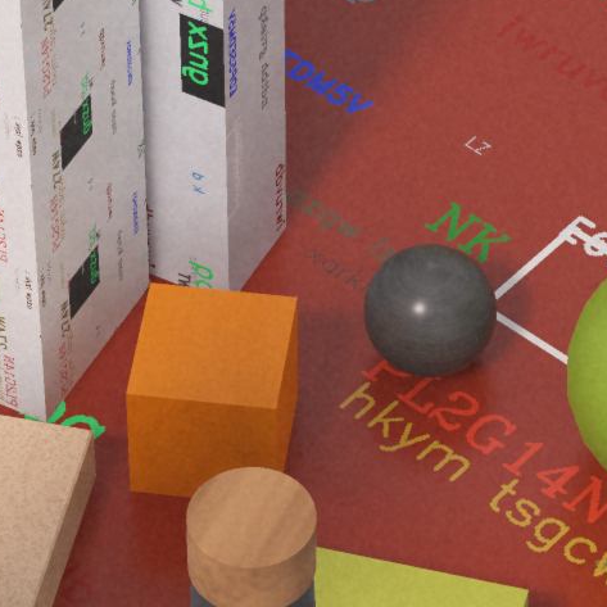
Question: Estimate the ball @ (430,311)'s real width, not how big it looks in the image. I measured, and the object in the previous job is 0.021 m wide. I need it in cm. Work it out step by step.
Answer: Depth ≈ 150.4 cm
Edge pixels: (363, 310), (495, 310)
Apparent span = 495 - 363 = 132 px
Focal length ≈ 4750 px
Real span = depth * apparent span / focal length = 150.4 * 132 / 4750 = 4.2 cm
